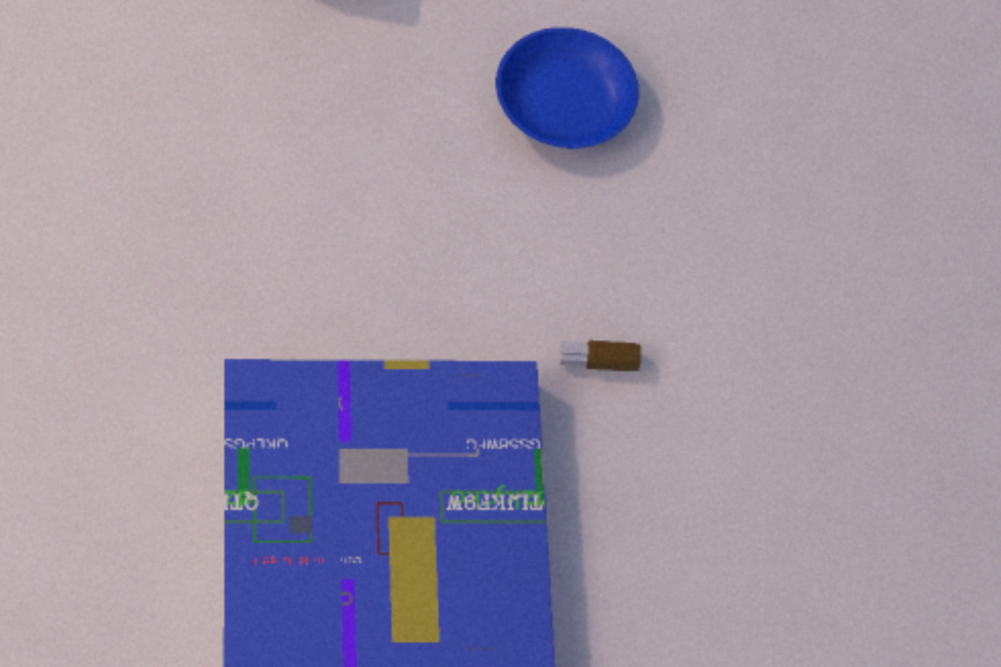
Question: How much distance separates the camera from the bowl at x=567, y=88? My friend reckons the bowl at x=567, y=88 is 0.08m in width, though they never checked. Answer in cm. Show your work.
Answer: Physical size ≈ 8.2 cm
Opposite edges: (501, 65), (634, 110)
Apparent size = √((634 - 501)² + (110 - 65)²) = 140 px
Focal length ≈ 2490 px
Depth = focal length · physical size / apparent size = 2490 · 8.2 / 140 = 145.8 cm
